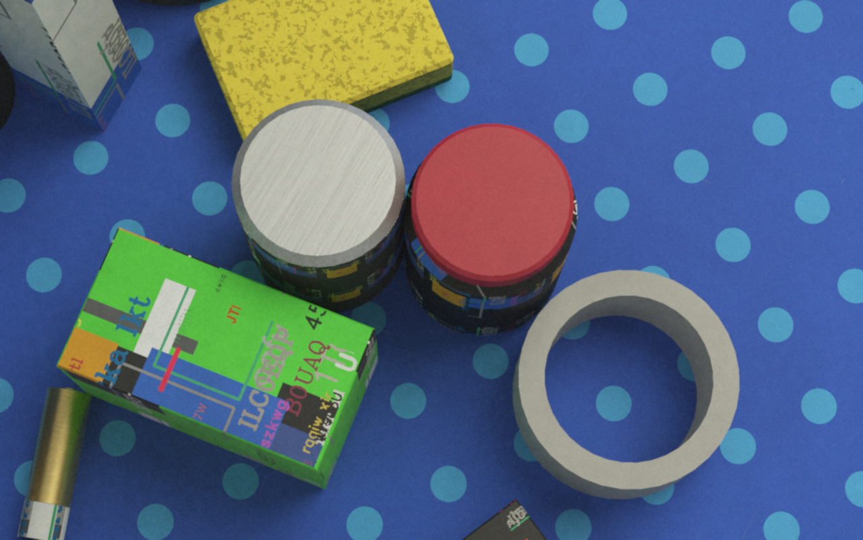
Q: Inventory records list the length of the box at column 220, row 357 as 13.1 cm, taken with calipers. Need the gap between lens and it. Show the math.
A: Actual size = 13.1 cm (your figure)
Opposite edges: (85, 302), (356, 411)
Apparent size = sqrt((356 - 85)**2 + (411 - 302)**2) = 292 px
Focal length ~ 1840 px
Depth = focal length * actual size / apparent size = 1840 * 13.1 / 292 = 82.5 cm
